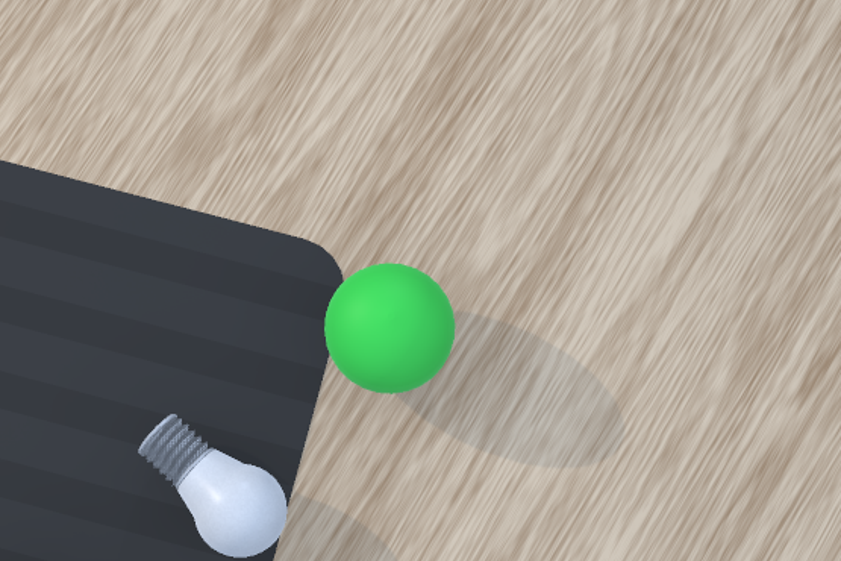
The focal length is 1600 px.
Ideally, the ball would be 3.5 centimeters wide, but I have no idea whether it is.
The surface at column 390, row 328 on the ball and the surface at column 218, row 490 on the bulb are 7 centimeters apart.
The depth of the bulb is 47.3 centimeters.
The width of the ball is 3.9 centimeters.
